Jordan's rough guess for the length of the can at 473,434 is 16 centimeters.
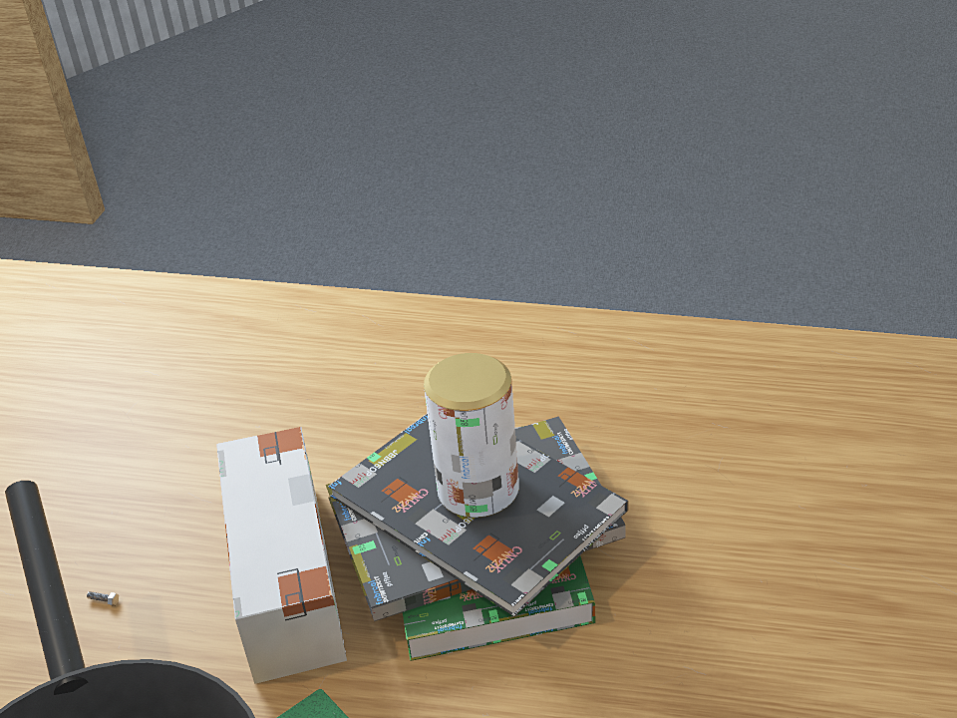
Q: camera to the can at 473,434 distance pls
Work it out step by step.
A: Actual size ≈ 13.2 cm
Endpoints: (463, 353), (484, 515)
Size in the image = √((484 - 463)² + (515 - 353)²) = 163 px
Focal length ≈ 1240 px
Distance from the camera = focal length · actual size / size in the image = 1240 · 13.2 / 163 = 100.4 cm
